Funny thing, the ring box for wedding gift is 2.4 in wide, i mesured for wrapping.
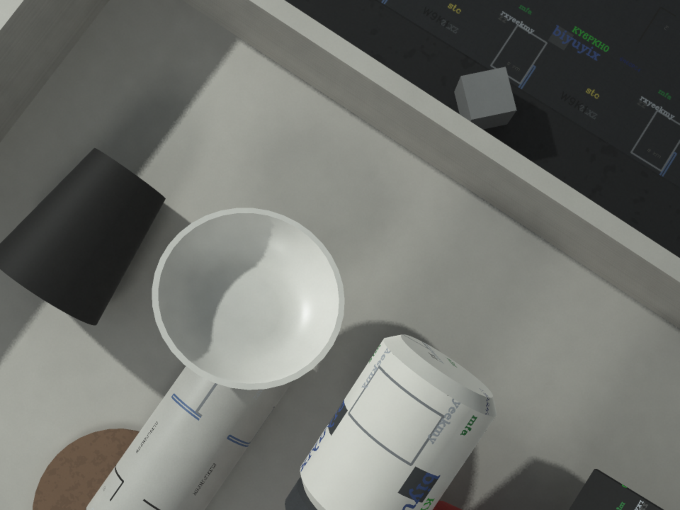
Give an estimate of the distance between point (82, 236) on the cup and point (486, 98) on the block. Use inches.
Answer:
9.5 in.
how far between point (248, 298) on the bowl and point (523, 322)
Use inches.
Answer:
6.6 in.
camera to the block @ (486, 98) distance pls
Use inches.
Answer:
18.4 in.
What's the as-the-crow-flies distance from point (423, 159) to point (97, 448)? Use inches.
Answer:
10.1 in.
